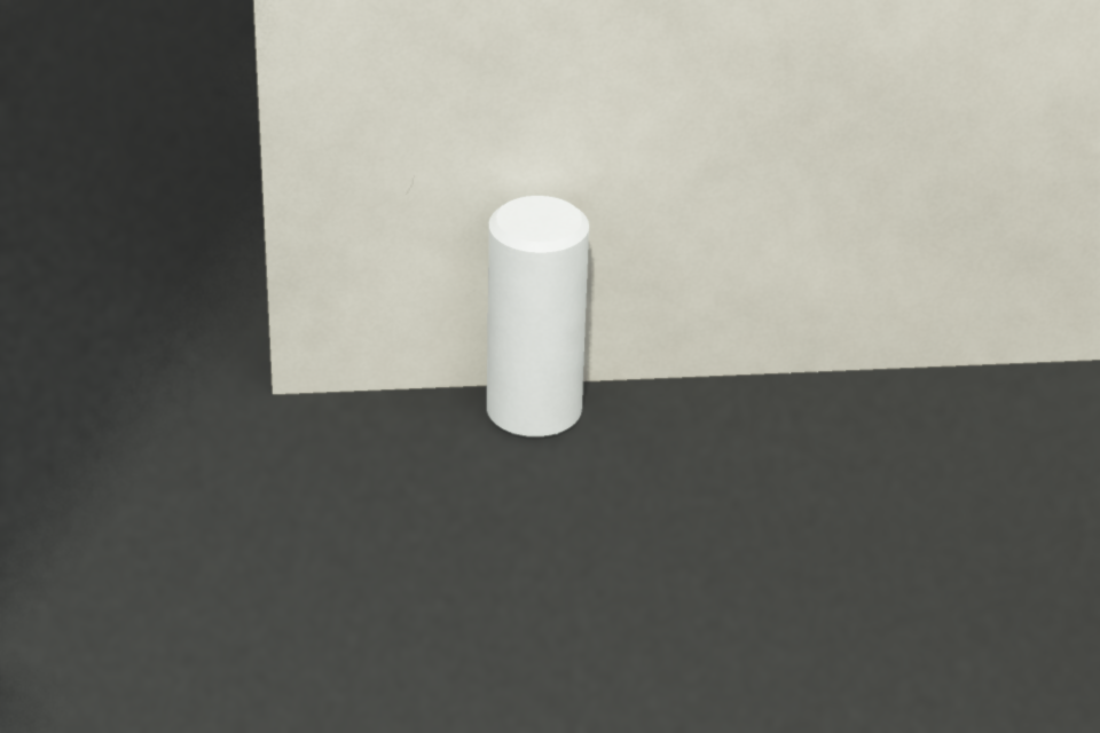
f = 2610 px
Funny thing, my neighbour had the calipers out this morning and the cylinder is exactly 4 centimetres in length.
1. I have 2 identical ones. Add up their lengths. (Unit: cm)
8 cm
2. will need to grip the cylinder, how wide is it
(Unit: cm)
1.5 cm
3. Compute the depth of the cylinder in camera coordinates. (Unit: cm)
41.1 cm
